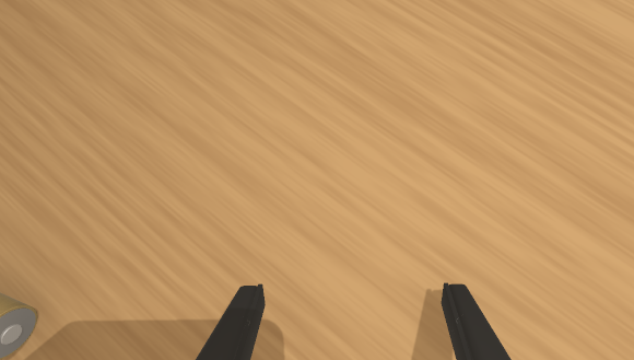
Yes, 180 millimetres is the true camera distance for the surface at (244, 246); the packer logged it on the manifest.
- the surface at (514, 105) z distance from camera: 168 millimetres.
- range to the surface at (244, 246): 180 millimetres.
